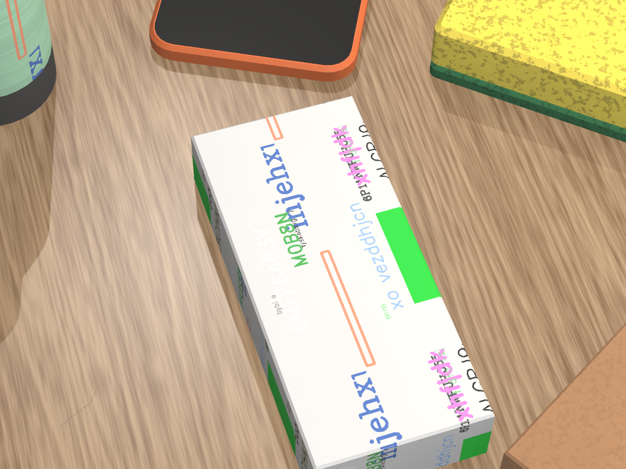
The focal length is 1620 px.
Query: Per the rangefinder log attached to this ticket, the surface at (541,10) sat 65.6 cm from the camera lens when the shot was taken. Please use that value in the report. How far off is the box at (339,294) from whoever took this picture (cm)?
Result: approximately 58 cm
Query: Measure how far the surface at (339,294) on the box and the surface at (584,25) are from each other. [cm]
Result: approximately 16.2 cm
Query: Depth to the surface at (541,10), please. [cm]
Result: 65.6 cm
